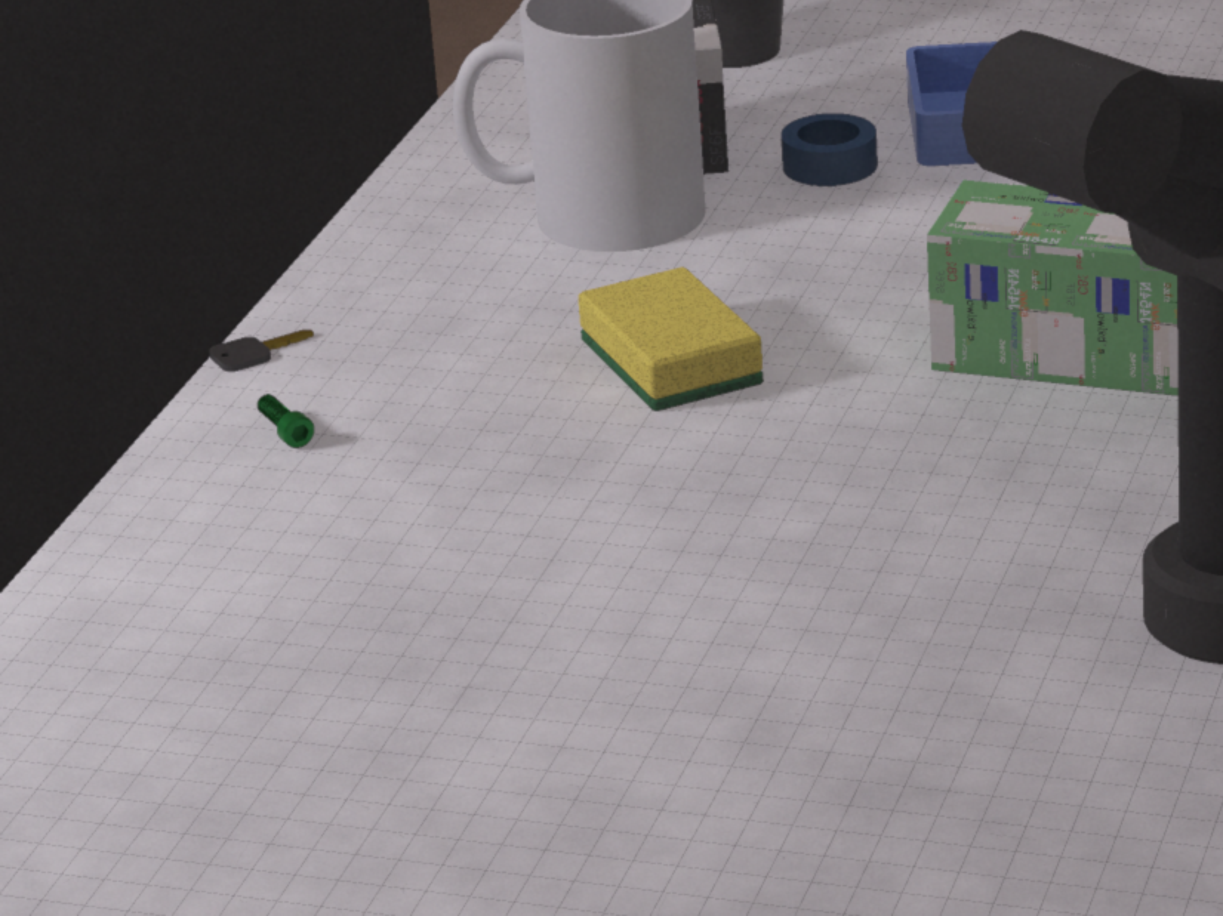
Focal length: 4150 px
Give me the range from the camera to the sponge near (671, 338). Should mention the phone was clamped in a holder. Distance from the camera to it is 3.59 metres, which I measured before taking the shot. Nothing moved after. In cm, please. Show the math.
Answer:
Distance from the camera = 359.0 cm (as stated)
No estimate is needed, so the answer is 359.0 cm.
